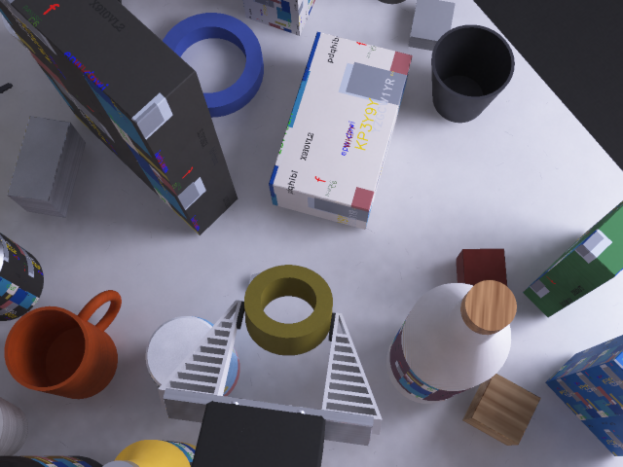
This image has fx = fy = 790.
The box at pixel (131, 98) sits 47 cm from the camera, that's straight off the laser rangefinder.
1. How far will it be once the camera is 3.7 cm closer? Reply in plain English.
That would be 43.3 cm.
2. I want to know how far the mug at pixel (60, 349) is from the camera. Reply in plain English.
The camera is separated from the mug at pixel (60, 349) by 67.4 cm.
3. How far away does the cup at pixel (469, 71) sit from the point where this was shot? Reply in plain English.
The camera sees the cup at pixel (469, 71) at a depth of 72.9 cm.
